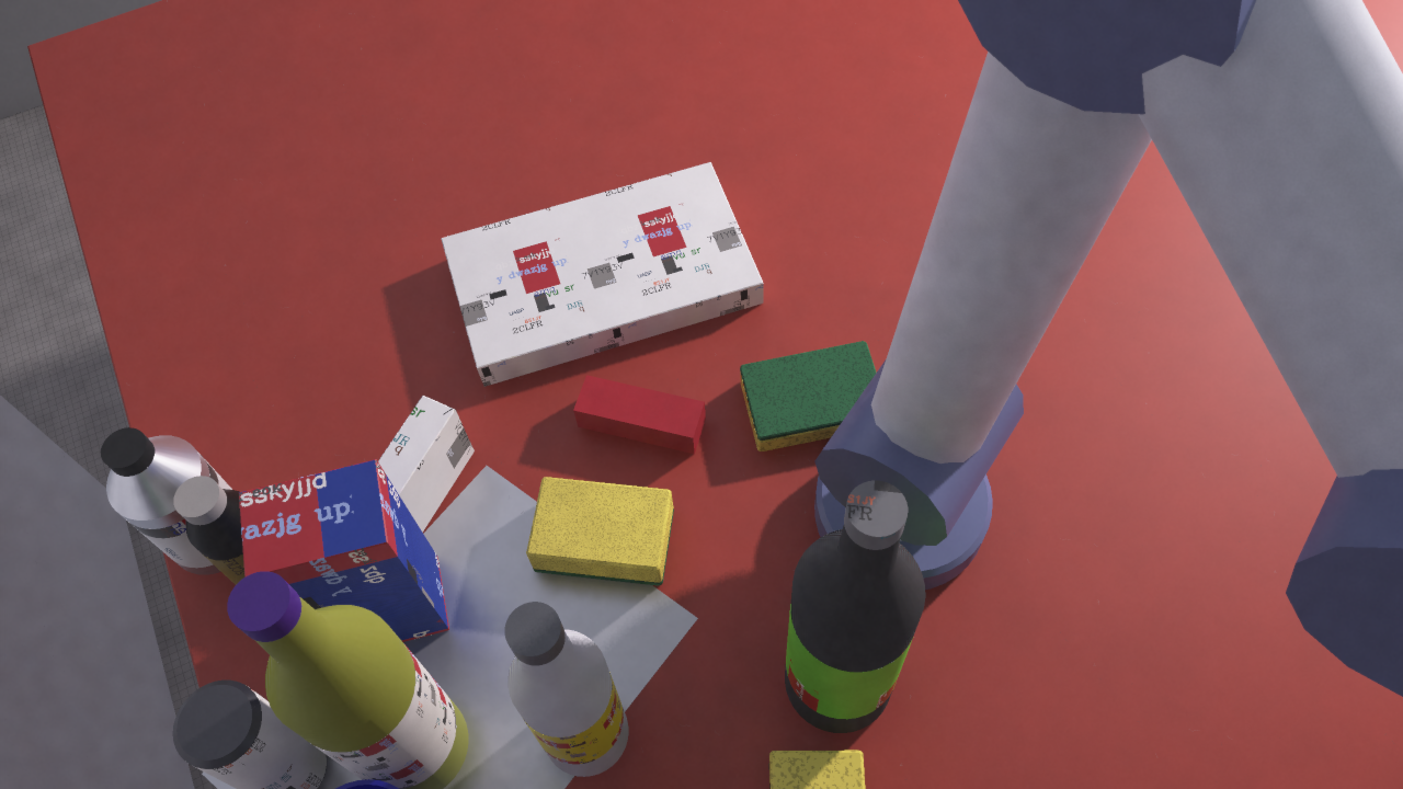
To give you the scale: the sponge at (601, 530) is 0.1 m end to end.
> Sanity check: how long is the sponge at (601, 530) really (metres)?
0.1 metres
